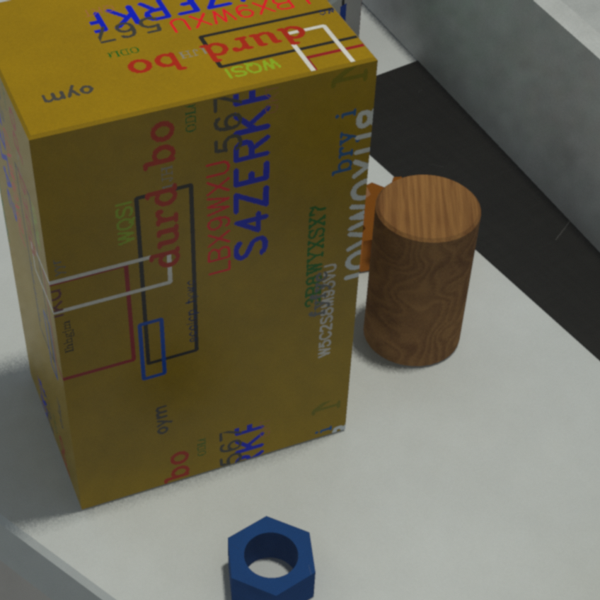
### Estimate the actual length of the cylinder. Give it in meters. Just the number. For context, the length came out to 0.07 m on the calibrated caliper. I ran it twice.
0.07

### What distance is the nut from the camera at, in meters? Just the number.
0.407

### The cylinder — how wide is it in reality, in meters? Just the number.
0.035

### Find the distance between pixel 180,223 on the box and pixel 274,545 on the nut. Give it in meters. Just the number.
0.115

